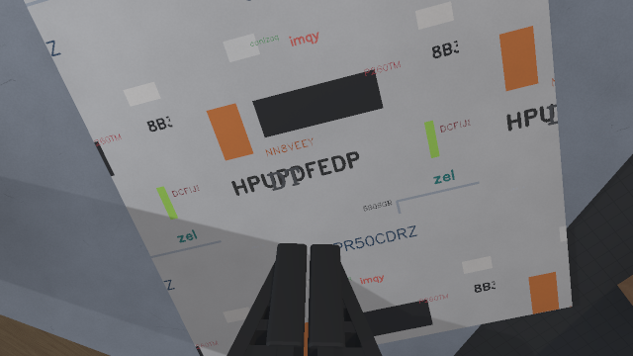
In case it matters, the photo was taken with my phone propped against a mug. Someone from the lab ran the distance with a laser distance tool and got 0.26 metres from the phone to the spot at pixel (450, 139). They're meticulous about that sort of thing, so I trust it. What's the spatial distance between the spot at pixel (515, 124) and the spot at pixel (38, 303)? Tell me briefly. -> 0.268 metres
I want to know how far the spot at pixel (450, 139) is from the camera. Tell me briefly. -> The camera is 0.26 metres from the spot at pixel (450, 139).
